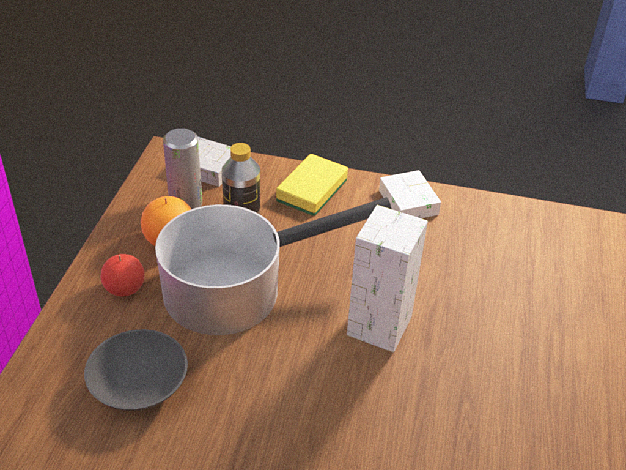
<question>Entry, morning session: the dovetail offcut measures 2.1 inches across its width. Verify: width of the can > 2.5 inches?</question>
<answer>No</answer>
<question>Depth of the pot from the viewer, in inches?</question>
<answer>49.6</answer>
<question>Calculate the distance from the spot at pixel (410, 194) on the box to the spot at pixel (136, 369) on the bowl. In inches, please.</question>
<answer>20.7</answer>
